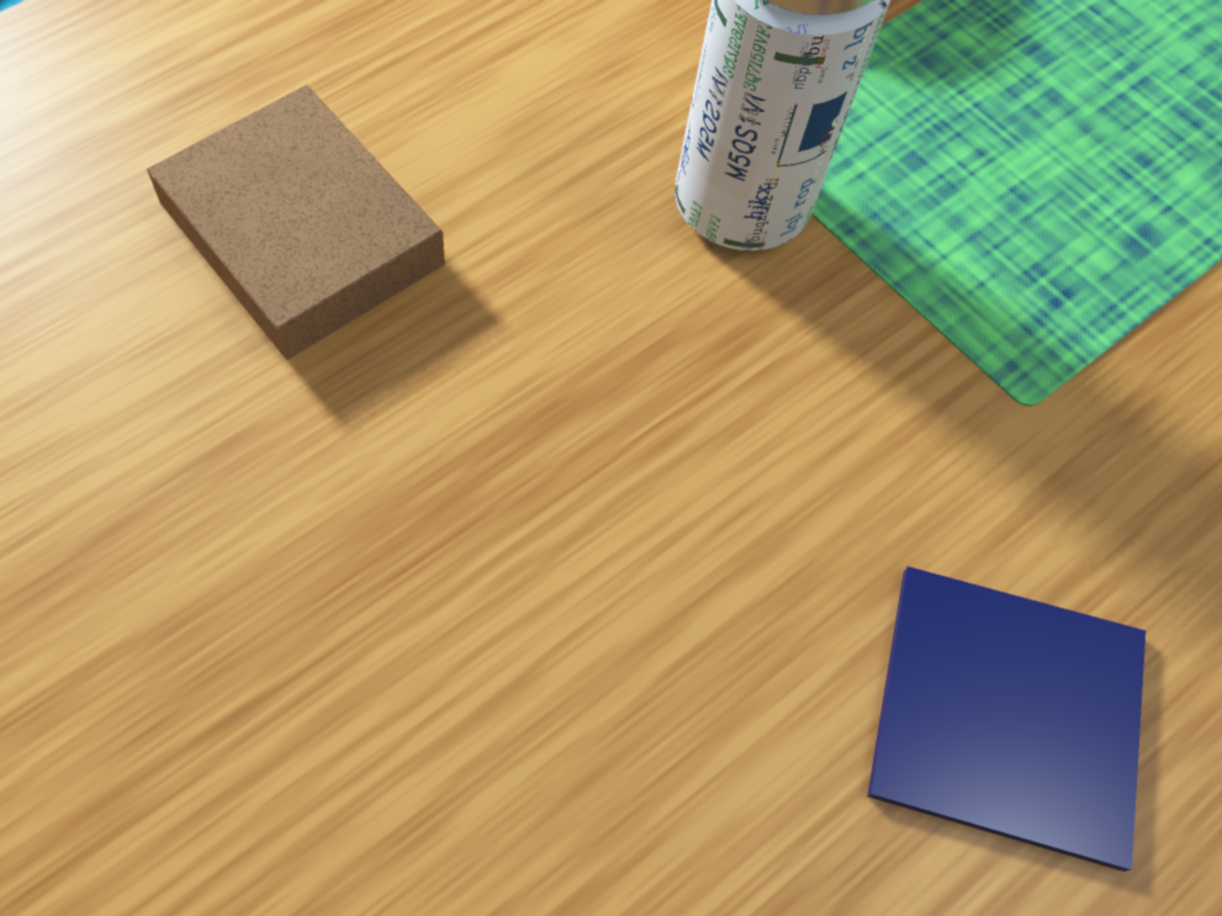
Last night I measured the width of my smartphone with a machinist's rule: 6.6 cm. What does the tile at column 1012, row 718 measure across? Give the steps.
Distance: about 44.8 cm
Edges: (885, 683), (1138, 751)
Apparent size = sqrt((1138 - 885)^2 + (751 - 683)^2) = 262 px
Focal length: about 1160 px
Actual size = distance * apparent size / focal length = 44.8 * 262 / 1160 = 10.1 cm
